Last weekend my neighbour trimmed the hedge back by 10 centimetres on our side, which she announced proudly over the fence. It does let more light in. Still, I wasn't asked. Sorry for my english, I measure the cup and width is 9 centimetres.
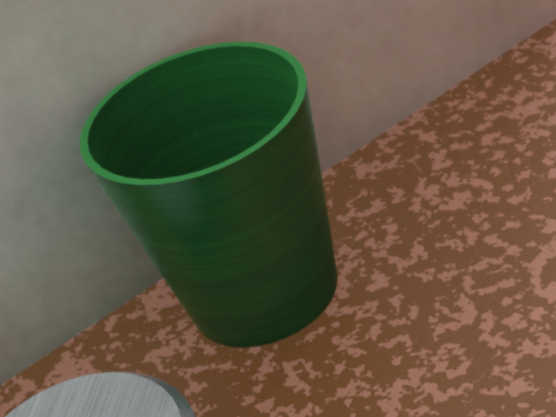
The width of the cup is 9 centimetres.
